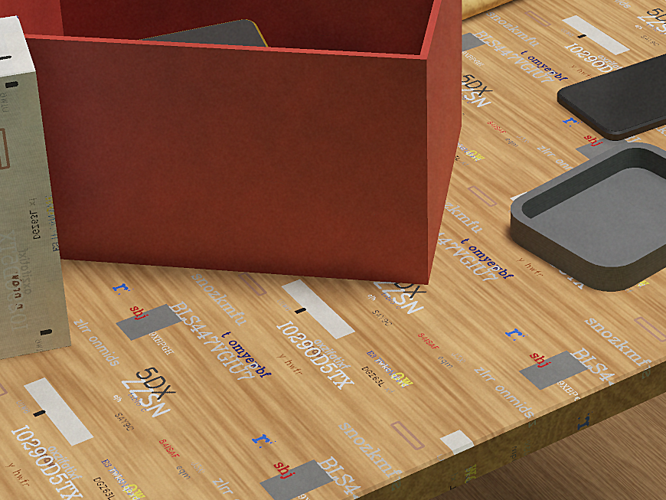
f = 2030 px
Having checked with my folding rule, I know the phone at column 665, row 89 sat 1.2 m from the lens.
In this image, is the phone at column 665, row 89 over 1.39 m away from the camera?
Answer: no
